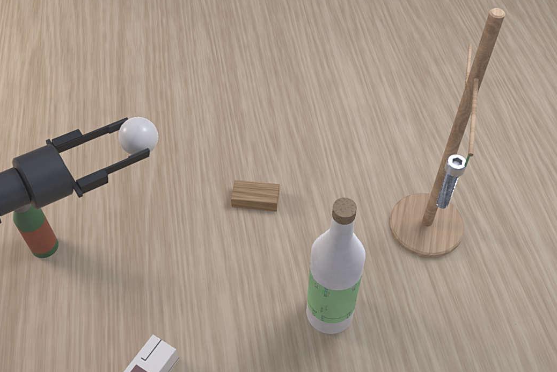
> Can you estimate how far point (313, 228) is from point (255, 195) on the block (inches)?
About 4.7 in
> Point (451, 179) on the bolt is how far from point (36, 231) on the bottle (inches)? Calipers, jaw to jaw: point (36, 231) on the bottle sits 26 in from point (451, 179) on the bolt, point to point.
26 in
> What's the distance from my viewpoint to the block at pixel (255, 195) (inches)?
About 46 in
